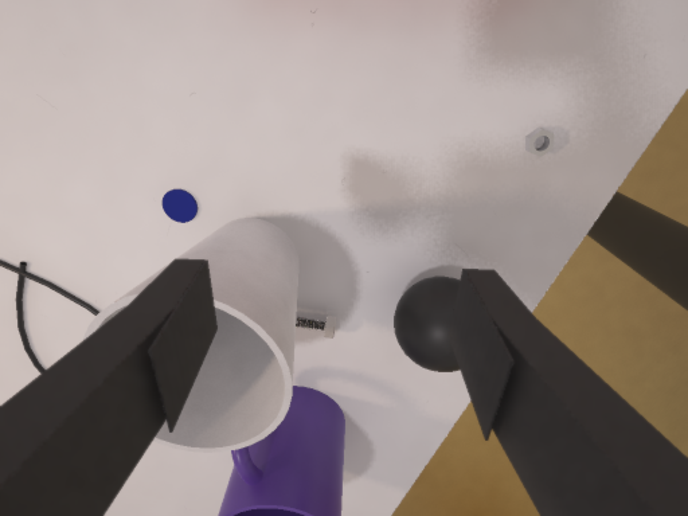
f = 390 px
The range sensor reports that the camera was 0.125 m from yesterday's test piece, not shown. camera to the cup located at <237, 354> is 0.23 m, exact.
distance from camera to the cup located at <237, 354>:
0.23 m
